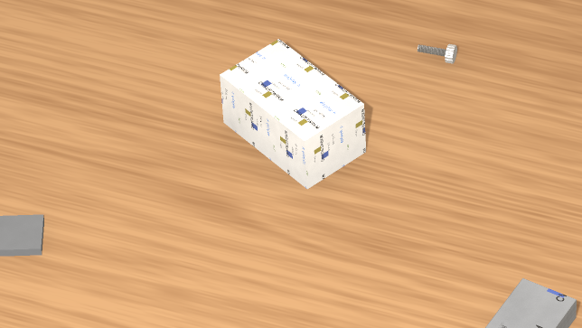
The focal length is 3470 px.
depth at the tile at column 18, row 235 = 3.37m
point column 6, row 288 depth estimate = 3.33m
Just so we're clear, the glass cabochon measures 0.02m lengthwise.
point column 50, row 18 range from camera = 3.6m
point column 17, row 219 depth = 3.39m
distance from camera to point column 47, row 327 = 3.29m
